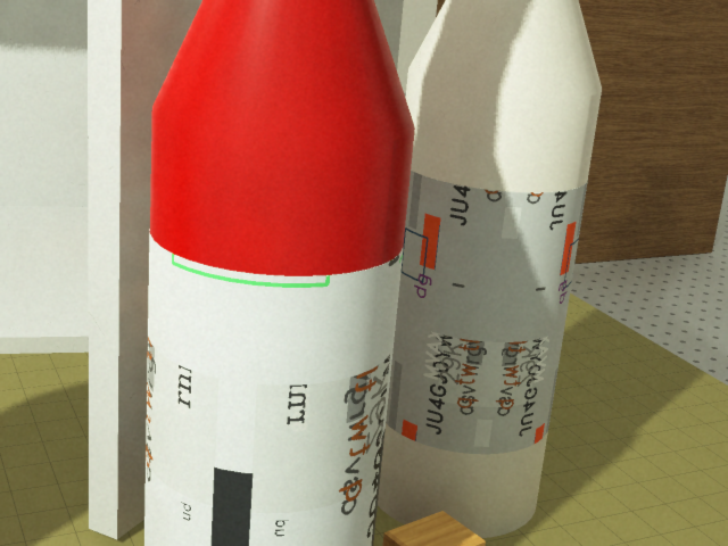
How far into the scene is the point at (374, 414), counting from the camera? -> 318 mm
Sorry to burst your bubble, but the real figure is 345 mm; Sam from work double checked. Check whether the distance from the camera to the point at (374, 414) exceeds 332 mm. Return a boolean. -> True
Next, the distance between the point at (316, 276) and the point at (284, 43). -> 67 mm
